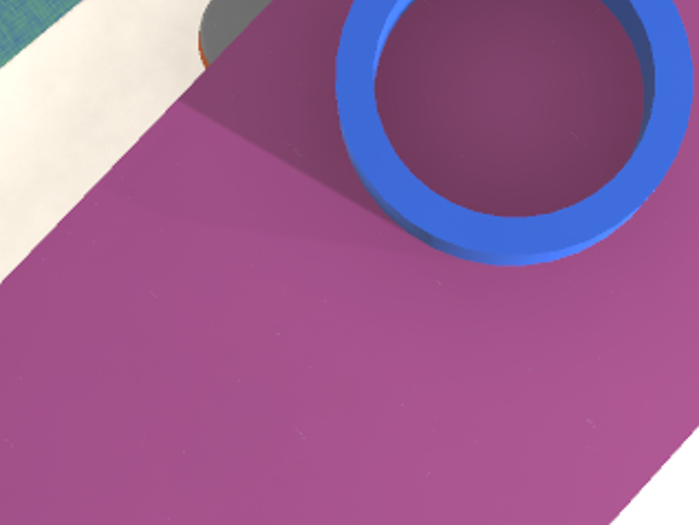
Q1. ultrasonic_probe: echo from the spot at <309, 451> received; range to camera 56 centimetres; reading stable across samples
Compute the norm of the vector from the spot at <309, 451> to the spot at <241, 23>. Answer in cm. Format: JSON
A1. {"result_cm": 54.2}

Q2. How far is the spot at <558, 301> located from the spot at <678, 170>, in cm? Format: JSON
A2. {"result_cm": 5}

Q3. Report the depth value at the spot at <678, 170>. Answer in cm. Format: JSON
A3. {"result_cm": 56.7}

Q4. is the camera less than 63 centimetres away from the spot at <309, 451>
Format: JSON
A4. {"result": true}

